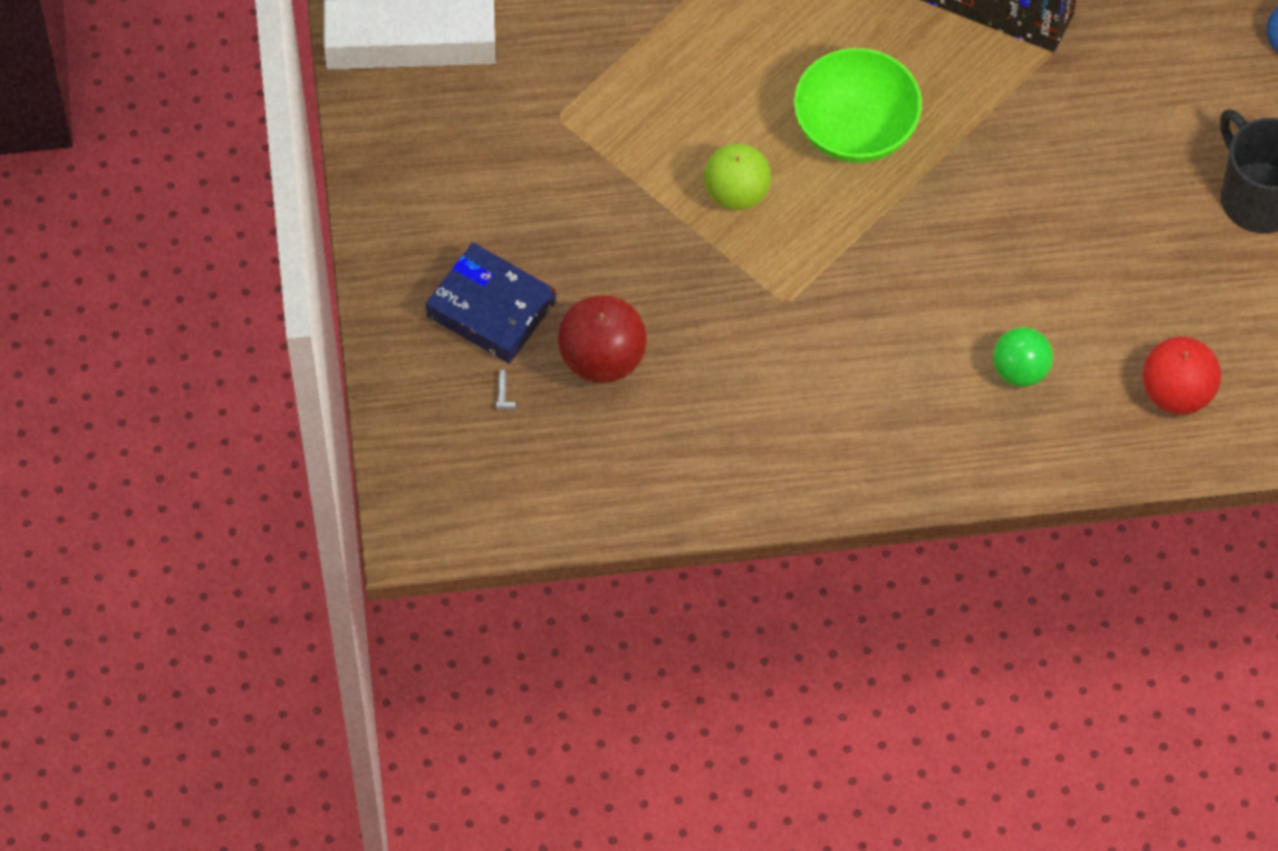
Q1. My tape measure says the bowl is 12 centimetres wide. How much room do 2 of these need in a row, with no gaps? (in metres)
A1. 0.24m.

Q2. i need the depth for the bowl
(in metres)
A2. 4.28m.

